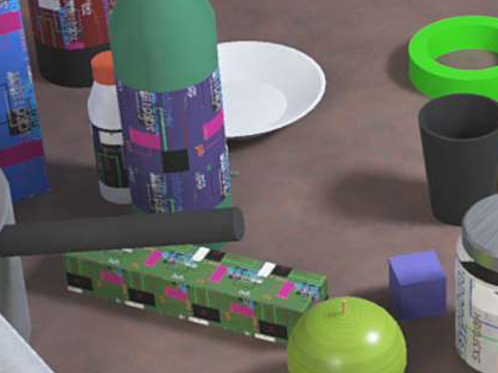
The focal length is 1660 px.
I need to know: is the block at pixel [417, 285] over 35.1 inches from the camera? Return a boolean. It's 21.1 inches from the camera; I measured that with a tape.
false

